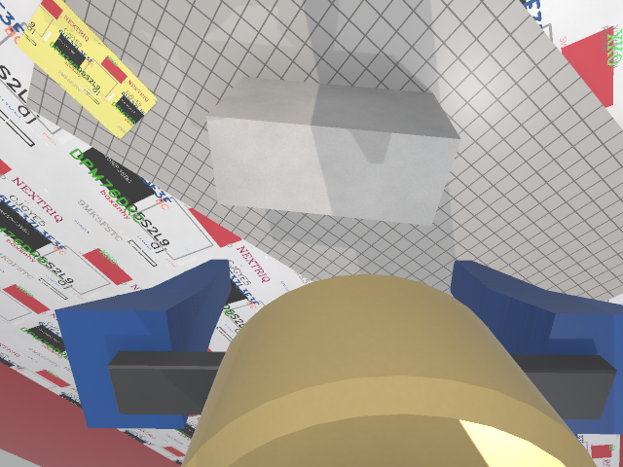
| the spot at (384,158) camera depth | 7.2 inches |
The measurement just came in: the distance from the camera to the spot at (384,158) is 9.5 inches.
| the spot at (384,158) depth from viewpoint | 9.5 inches |
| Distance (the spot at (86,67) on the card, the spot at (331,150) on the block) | 10.3 inches |
